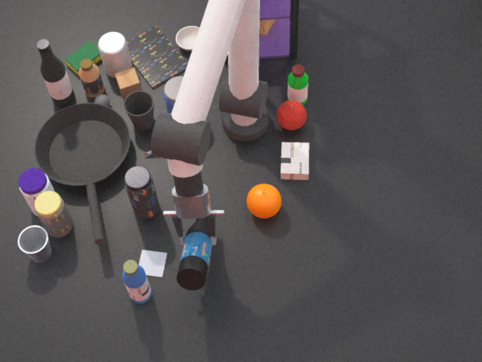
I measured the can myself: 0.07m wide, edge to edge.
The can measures 0.07m across.
